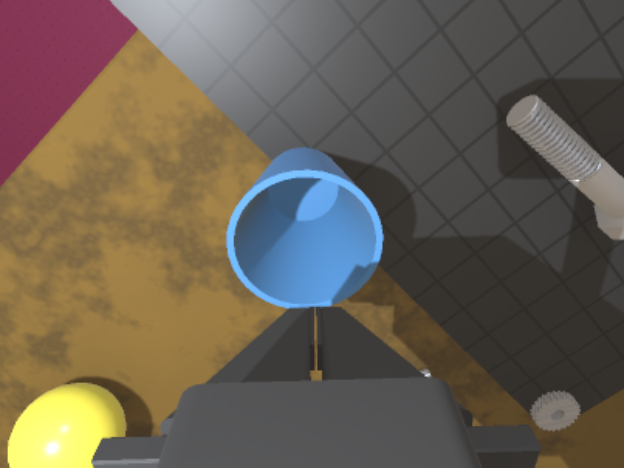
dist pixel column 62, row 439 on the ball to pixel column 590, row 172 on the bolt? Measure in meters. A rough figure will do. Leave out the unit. 0.34
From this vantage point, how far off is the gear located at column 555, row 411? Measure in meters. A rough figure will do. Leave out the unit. 0.34
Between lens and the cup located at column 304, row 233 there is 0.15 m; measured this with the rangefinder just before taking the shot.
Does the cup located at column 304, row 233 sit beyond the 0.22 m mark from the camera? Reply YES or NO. NO
